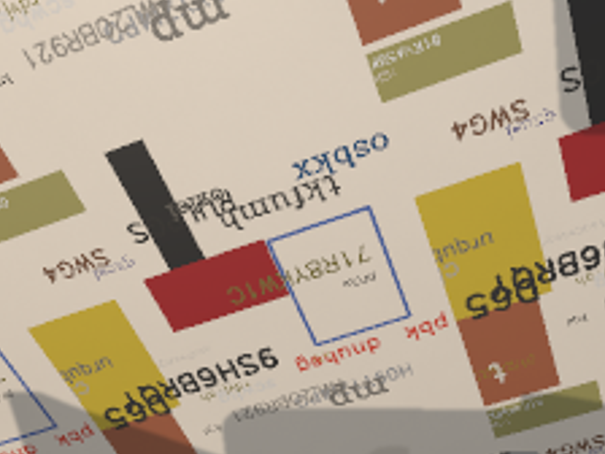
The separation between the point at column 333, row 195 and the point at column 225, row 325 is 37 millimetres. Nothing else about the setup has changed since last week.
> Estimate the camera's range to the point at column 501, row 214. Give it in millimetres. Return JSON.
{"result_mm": 122}
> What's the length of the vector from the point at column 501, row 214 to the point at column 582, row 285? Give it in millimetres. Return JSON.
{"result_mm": 24}
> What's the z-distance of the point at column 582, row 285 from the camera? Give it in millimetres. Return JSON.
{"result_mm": 128}
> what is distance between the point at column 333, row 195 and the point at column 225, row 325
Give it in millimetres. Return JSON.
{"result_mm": 37}
